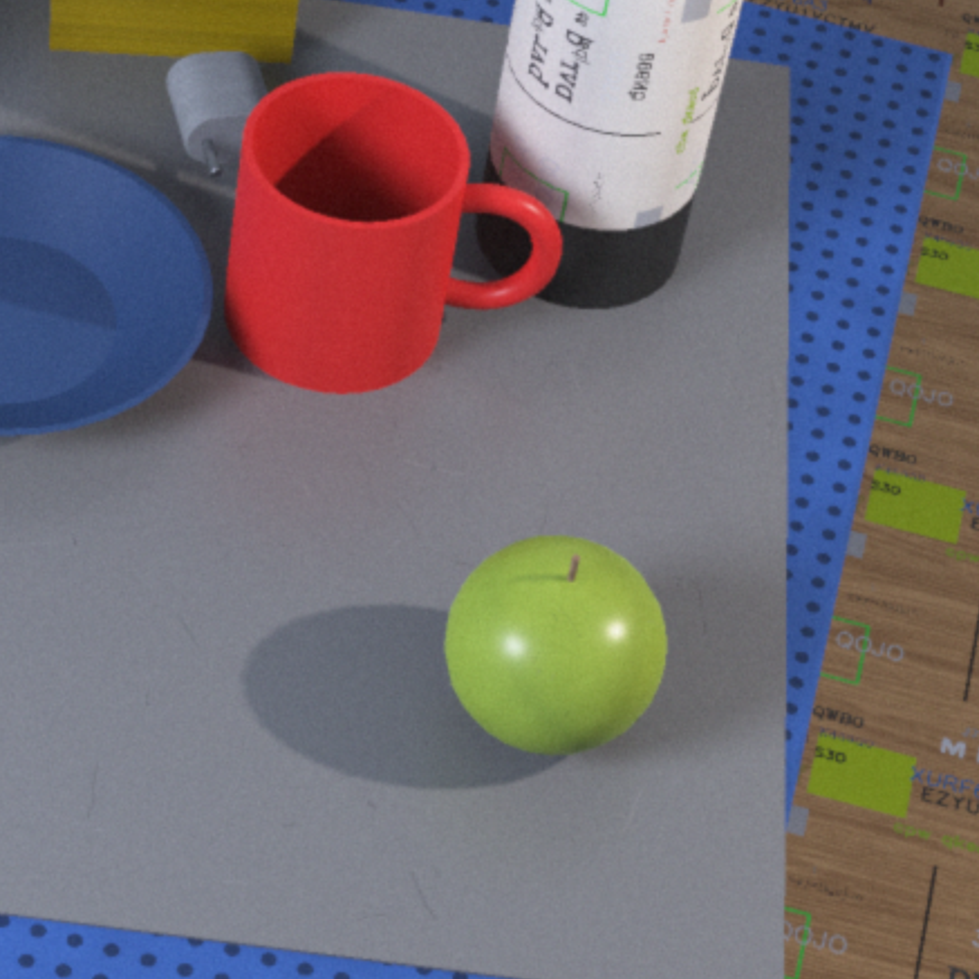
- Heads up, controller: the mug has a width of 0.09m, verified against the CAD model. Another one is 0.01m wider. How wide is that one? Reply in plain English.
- That comes to 0.1m.
